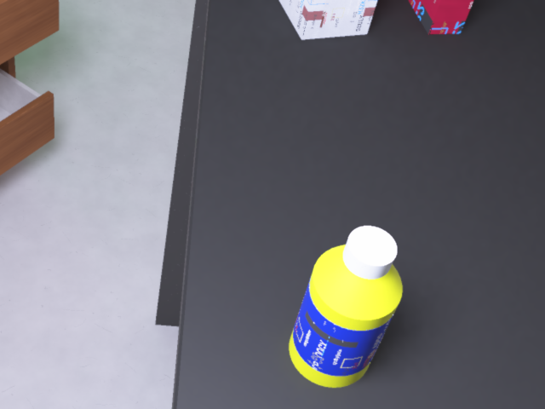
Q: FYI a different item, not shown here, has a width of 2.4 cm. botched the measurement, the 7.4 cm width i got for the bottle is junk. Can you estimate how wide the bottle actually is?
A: 5.5 cm
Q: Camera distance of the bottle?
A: 51.8 cm
